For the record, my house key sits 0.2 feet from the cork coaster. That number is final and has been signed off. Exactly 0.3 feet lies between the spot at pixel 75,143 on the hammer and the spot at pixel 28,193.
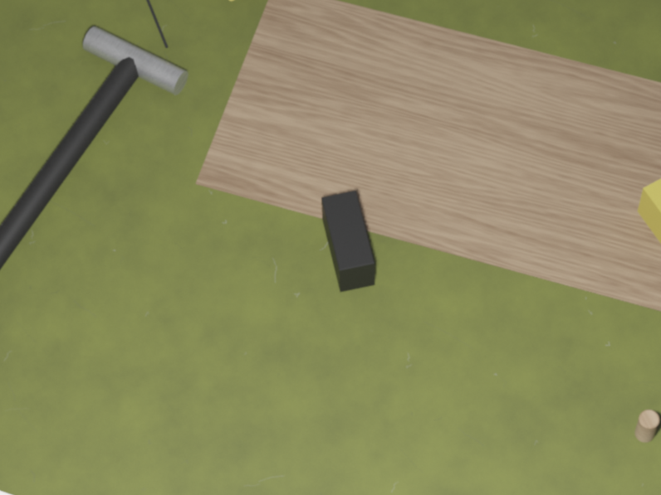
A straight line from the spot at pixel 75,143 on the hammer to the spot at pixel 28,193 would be 0.3 feet long.
